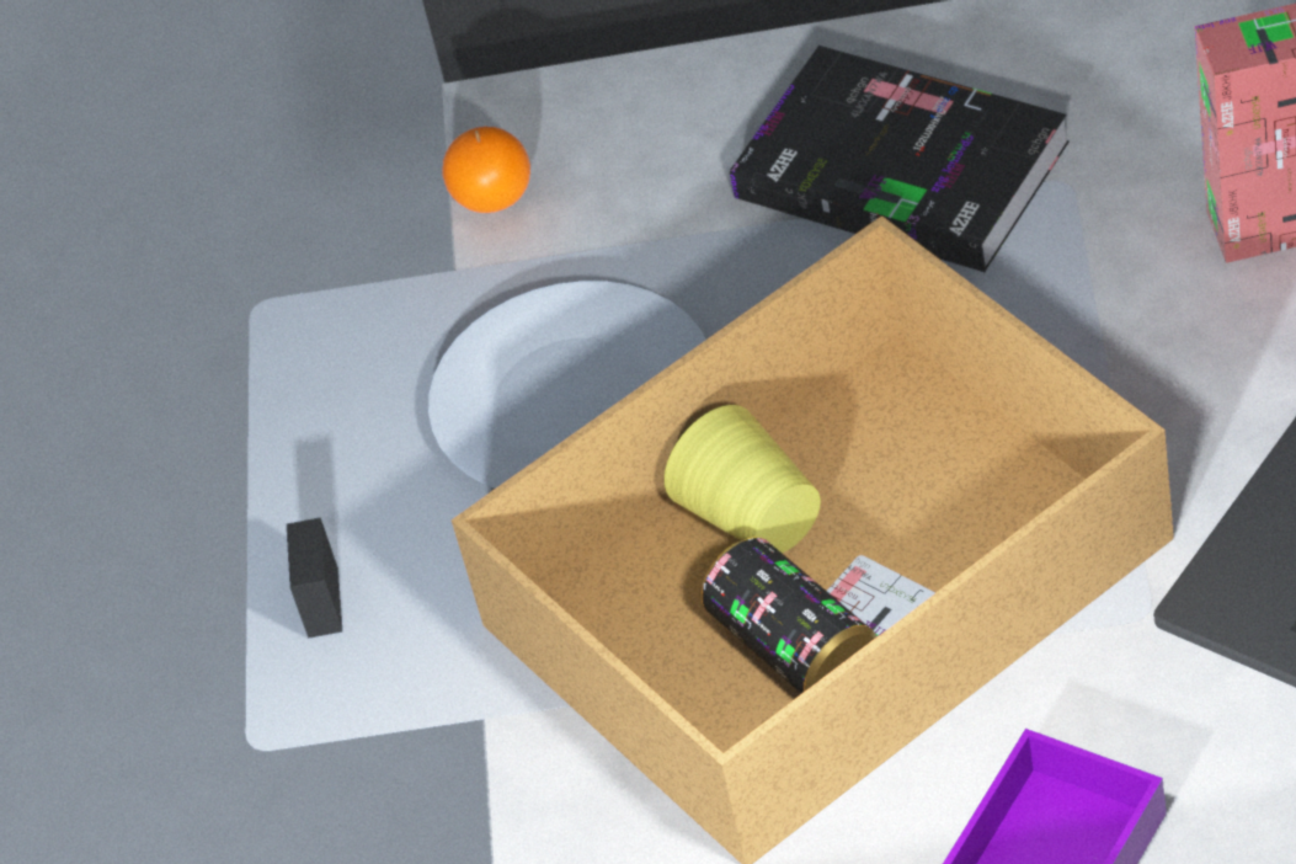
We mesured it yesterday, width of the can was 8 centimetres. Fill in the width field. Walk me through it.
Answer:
Physical size = 8.0 cm, as given
So the width is 8.0 cm.
